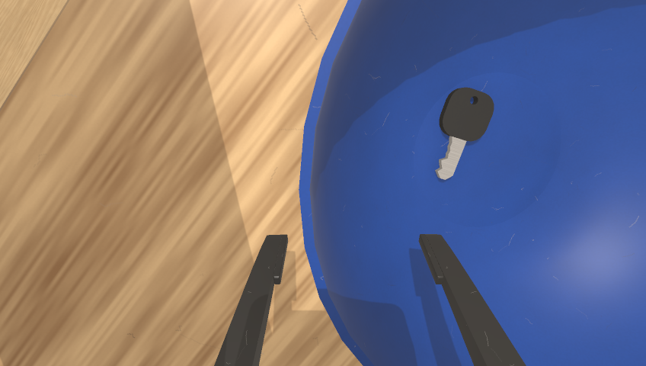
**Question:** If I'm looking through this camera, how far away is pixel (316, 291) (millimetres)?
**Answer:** 170 millimetres

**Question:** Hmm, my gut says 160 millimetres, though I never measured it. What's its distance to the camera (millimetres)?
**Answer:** 170 millimetres

